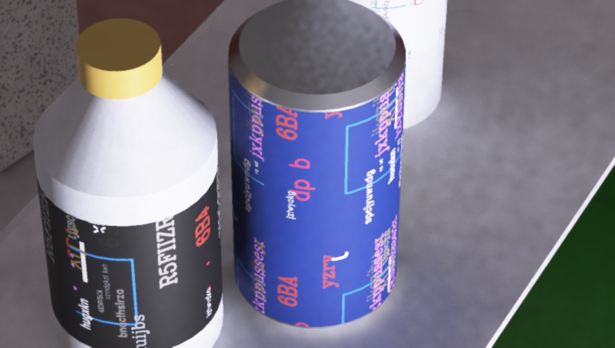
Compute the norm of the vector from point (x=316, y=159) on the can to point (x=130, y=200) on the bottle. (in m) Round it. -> 0.07 m
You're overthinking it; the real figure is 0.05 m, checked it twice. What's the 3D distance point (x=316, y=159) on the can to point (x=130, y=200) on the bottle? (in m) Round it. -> 0.05 m
